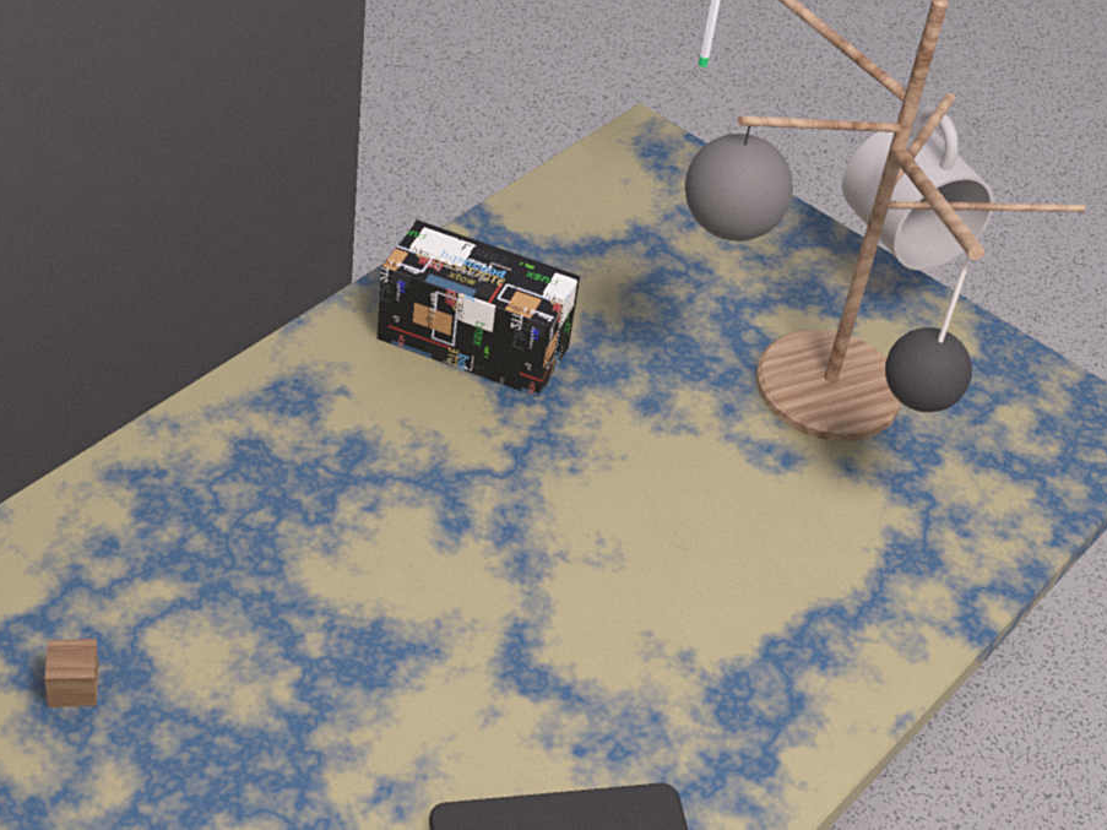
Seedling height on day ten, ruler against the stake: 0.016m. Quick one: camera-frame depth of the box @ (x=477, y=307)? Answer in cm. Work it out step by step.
Real size ~ 15.0 cm
Edge pixels: (381, 274), (569, 340)
Apparent size = sqrt((569 - 381)**2 + (340 - 274)**2) = 199 px
Focal length ~ 1920 px
Distance from the camera = focal length * real size / apparent size = 1920 * 15.0 / 199 = 144.7 cm
